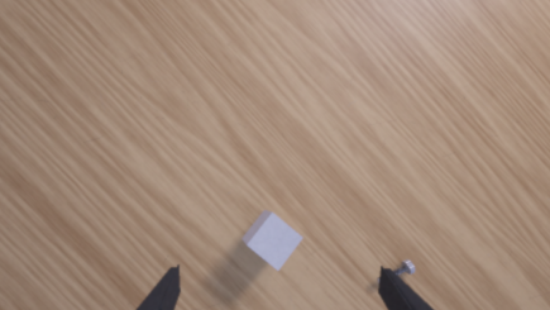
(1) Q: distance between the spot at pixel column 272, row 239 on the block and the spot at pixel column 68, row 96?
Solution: Approximately 6.2 inches.
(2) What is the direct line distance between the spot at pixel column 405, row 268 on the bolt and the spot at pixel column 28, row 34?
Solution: Just about 11.6 inches.
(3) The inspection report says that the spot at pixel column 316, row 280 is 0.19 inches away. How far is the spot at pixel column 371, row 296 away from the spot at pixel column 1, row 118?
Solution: That's roughly 10.5 inches.
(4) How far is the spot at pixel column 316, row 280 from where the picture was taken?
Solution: 0.19 inches can't be right. It looks like about 8.9 inches.
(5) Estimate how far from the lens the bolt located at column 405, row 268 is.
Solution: Maybe 9.2 inches.
